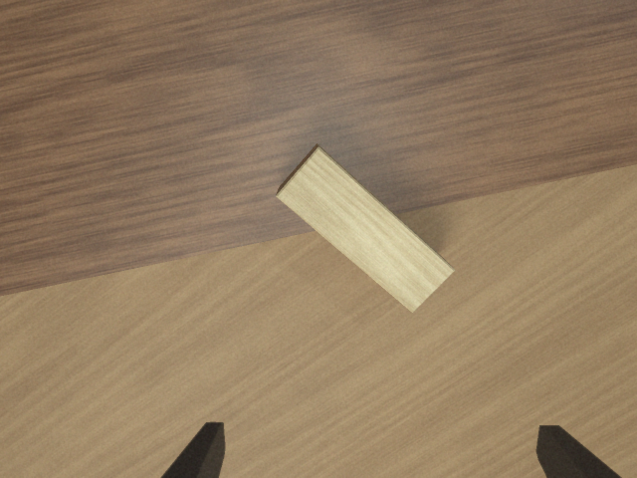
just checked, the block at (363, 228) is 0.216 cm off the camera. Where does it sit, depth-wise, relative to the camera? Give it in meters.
That 0.216 cm doesn't fit this picture. I'd estimate 0.216 m.
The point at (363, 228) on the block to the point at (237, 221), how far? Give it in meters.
Approximately 0.069 m.
